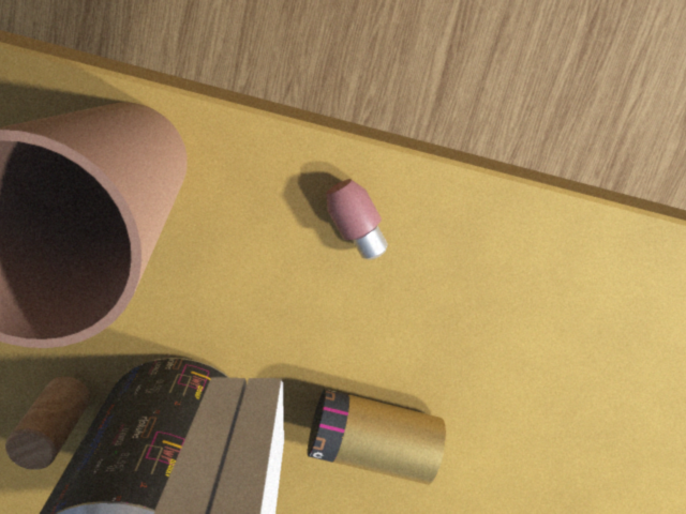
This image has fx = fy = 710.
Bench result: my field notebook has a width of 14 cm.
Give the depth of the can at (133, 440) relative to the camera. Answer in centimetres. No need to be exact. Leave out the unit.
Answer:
28
